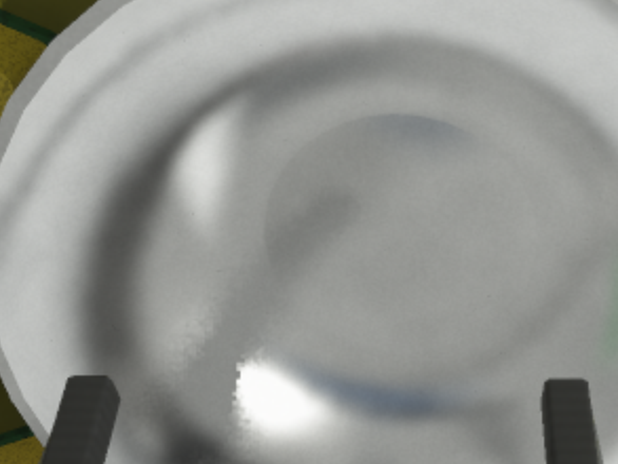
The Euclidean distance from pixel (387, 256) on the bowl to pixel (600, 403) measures 0.065 metres.
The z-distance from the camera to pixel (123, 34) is 0.172 metres.
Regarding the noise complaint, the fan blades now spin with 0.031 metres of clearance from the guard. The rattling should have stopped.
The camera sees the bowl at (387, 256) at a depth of 0.222 metres.
